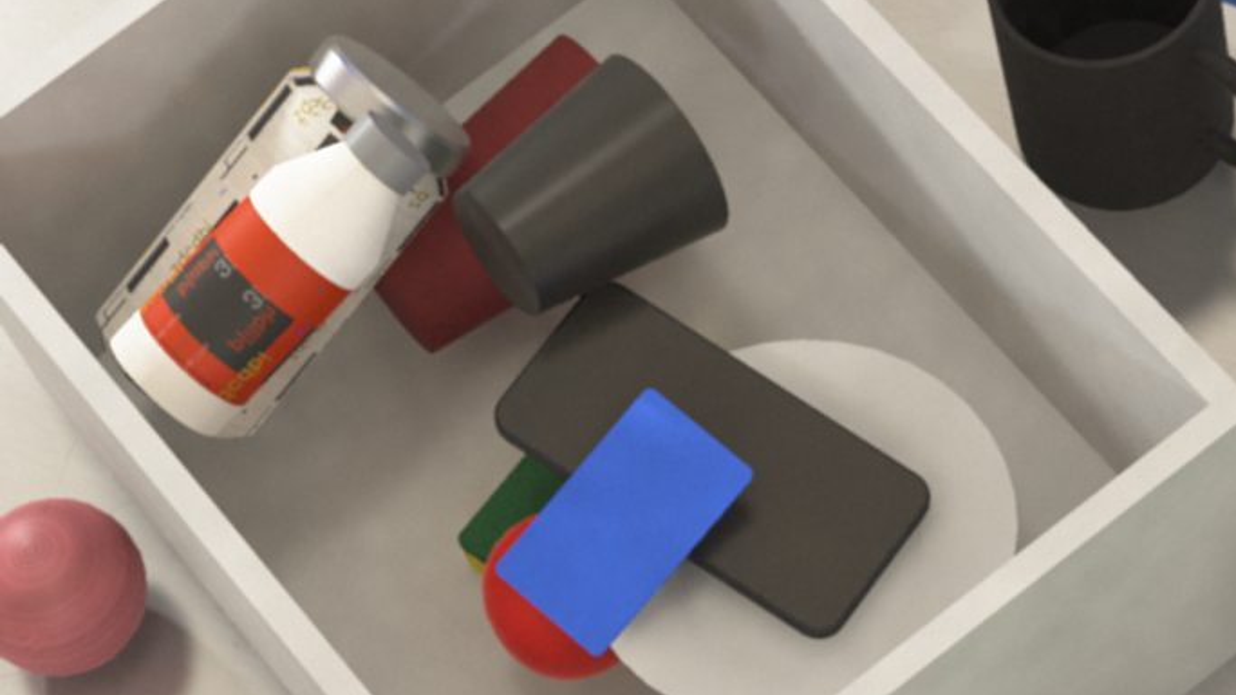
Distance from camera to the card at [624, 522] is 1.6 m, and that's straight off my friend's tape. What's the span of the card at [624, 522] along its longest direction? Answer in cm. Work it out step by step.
Depth ≈ 160.0 cm (as stated)
Edge pixels: (546, 613), (701, 430)
Span in pixels = √((701 - 546)² + (613 - 430)²) = 240 px
Focal length ≈ 4620 px
True span = depth × span in pixels / focal length = 160.0 × 240 / 4620 = 8.3 cm
